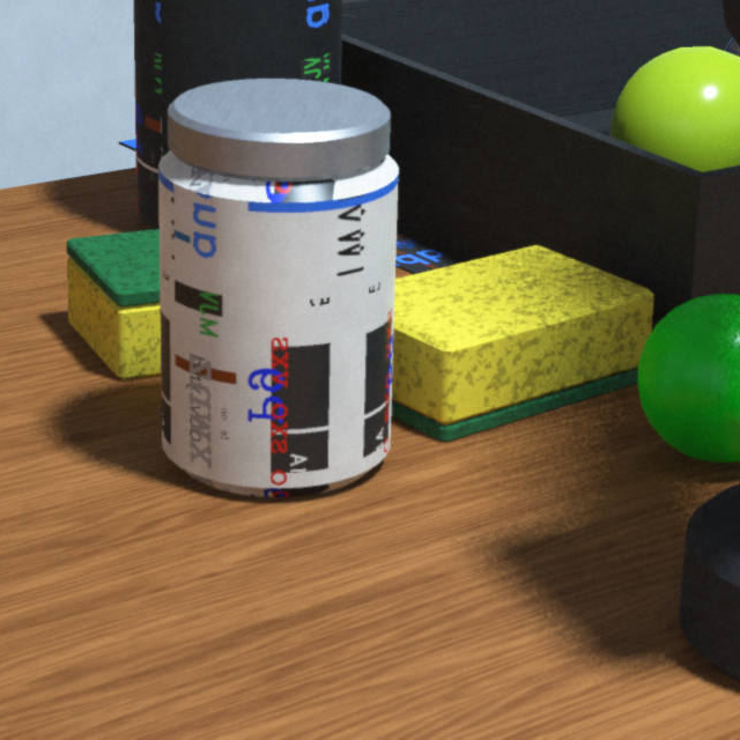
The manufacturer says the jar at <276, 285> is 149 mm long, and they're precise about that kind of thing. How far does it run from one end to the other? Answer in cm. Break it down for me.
Real size = 14.9 cm (given)
Answer: 14.9 cm
